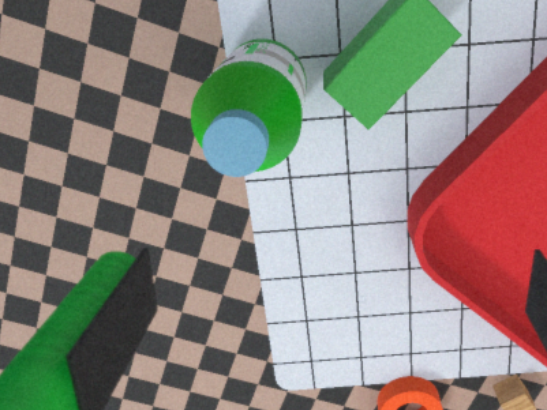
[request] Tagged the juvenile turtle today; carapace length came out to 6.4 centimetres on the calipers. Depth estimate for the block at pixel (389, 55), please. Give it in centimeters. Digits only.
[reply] 31
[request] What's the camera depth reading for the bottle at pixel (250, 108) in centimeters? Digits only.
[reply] 26.3
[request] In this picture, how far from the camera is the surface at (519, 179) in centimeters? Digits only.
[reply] 39.1
